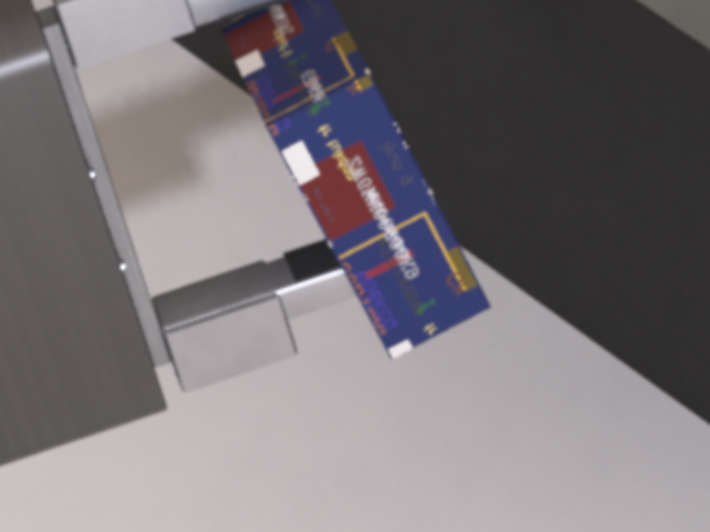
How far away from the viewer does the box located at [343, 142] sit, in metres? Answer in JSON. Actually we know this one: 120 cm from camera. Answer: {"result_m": 1.2}
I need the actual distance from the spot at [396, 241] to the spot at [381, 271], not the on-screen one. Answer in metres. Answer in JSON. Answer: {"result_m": 0.01}
